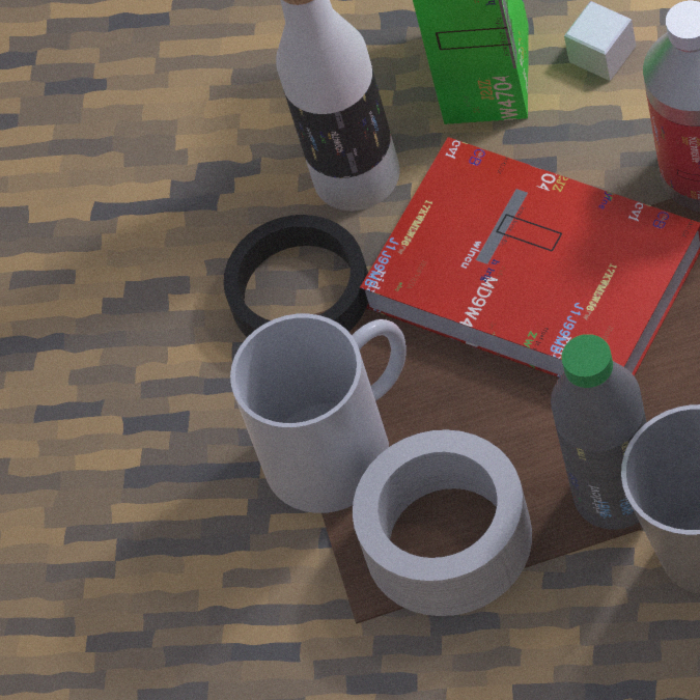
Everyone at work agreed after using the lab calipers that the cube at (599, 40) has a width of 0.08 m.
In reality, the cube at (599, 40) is 0.08 m wide.
